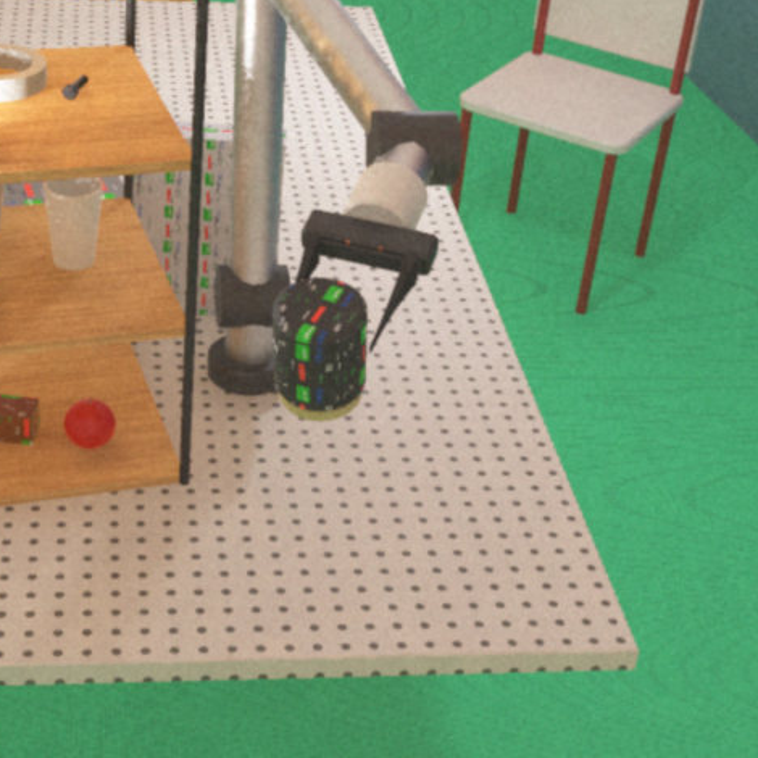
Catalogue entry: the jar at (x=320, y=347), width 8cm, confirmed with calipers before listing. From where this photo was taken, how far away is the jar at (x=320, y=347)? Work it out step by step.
Real span: about 8.0 cm (given)
Edge pixels: (274, 349), (365, 349)
Span in pixels = 365 - 274 = 91 px
Focal length: about 1560 px
Depth = focal length * real span / span in pixels = 1560 * 8.0 / 91 = 137.1 cm
